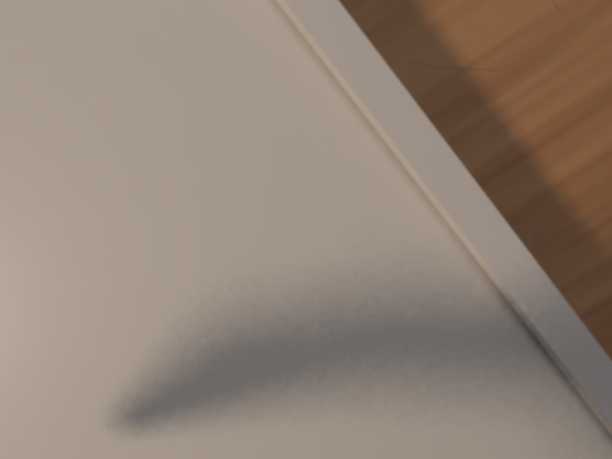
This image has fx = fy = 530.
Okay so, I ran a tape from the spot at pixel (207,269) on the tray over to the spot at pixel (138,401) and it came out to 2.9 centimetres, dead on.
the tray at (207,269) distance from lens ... 9.3 centimetres
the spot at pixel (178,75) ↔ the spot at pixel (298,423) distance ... 6.6 centimetres
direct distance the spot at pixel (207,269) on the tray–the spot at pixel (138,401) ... 2.9 centimetres
